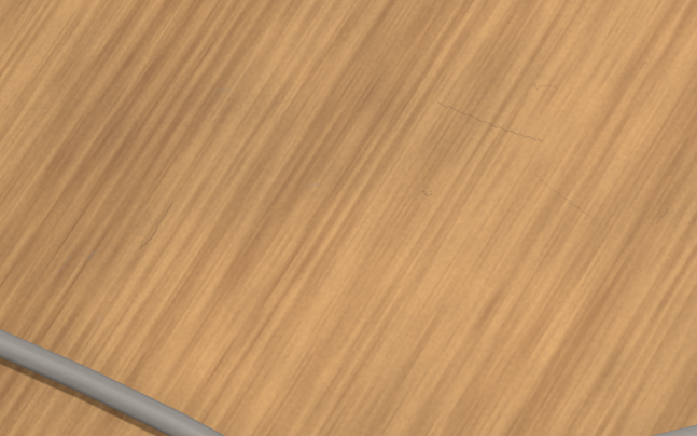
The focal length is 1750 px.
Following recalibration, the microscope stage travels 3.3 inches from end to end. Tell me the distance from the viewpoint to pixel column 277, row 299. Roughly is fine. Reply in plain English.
Seen from the camera, pixel column 277, row 299 lies at a depth of 13 inches.

